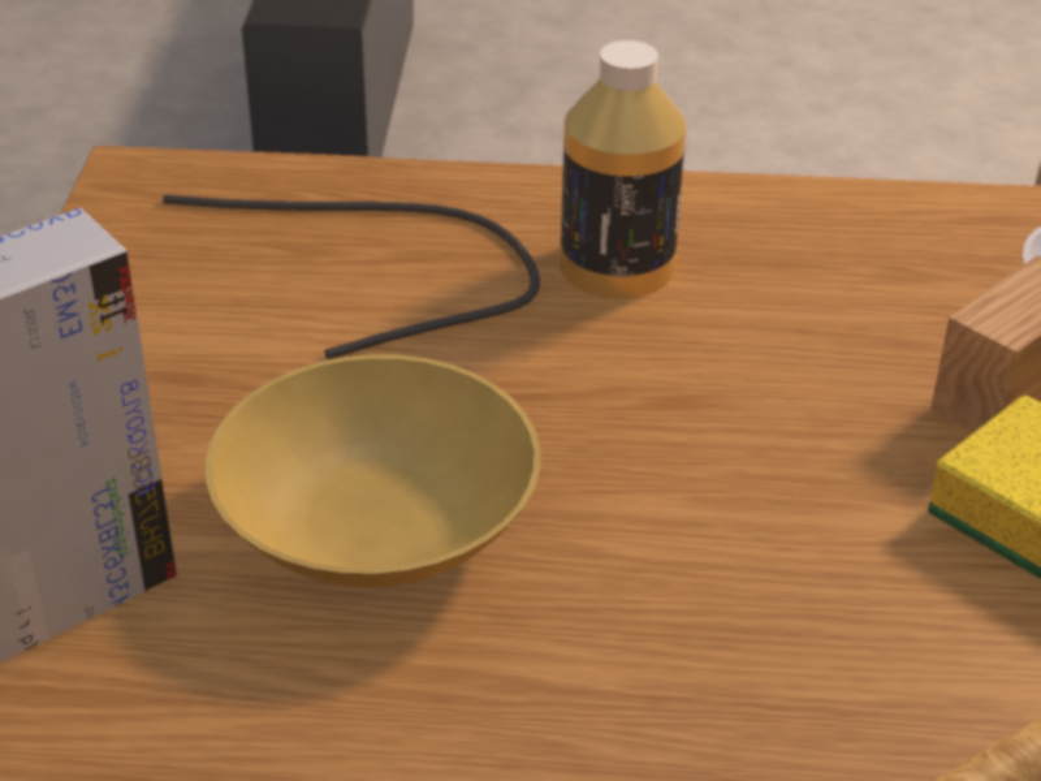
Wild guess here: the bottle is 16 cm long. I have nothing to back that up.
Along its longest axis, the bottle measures 14 cm.
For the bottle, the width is 6.4 cm.
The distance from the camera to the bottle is 91.5 cm.
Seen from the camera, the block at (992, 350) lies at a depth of 84.5 cm.
